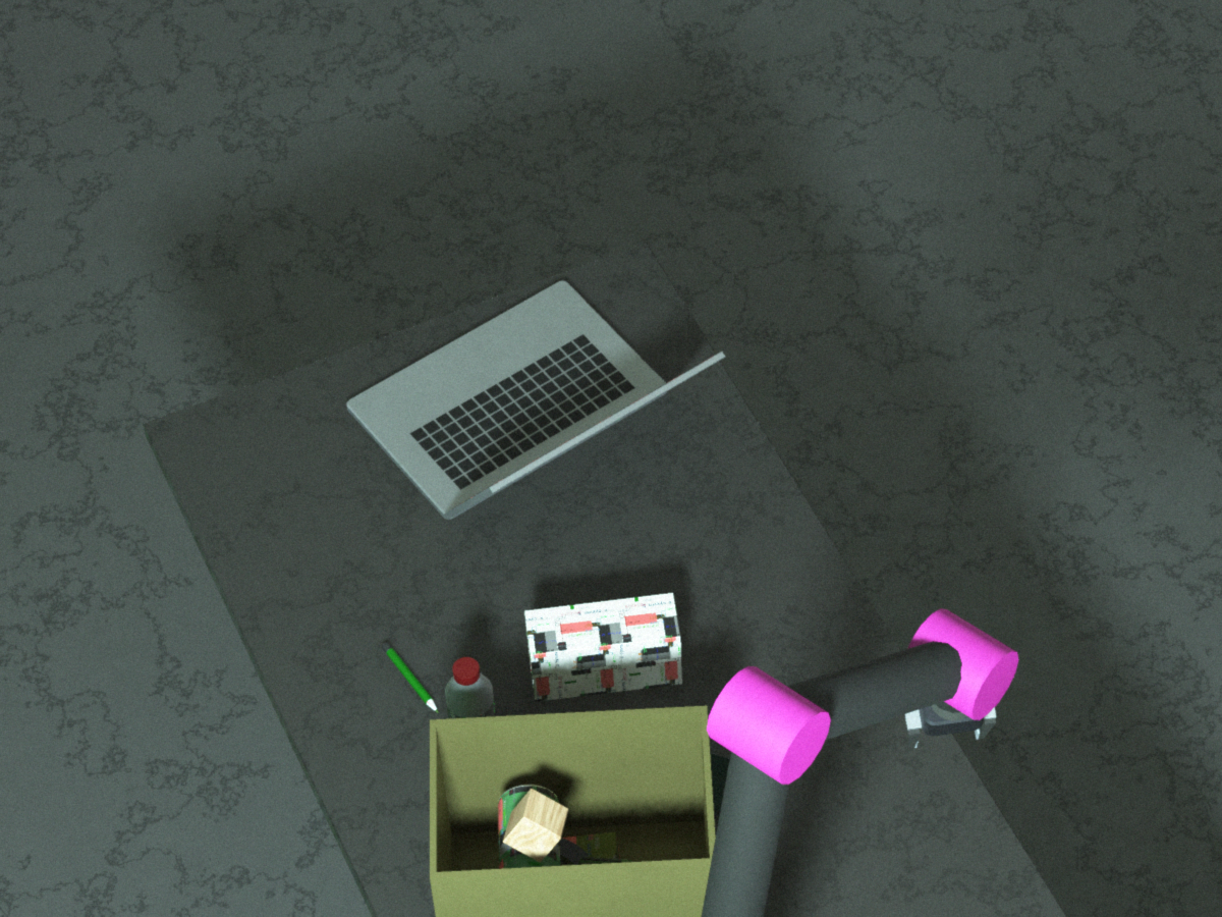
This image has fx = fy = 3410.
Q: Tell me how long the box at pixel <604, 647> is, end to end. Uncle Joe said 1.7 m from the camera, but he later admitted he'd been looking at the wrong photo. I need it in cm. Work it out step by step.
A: Depth: about 389.8 cm
Edges: (530, 656), (679, 638)
Apparent span = sqrt((679 - 530)^2 + (656 - 638)^2) = 150 px
True span = depth * apparent span / focal length = 389.8 * 150 / 3410 = 17.1 cm
